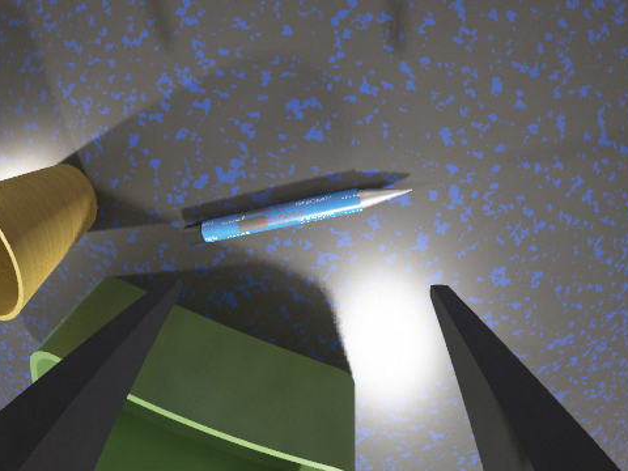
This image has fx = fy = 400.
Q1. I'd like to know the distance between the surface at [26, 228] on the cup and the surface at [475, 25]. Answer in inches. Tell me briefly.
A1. Estimated: 9.8 in.

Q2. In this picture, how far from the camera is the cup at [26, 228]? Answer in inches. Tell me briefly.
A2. Roughly 6.4 in from the viewpoint.

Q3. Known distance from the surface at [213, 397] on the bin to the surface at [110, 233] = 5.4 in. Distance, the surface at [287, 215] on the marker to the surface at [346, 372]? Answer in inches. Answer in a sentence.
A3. It comes to 5.5 in.

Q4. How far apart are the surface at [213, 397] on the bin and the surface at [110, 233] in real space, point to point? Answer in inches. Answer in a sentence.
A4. The answer is 5.4 in.

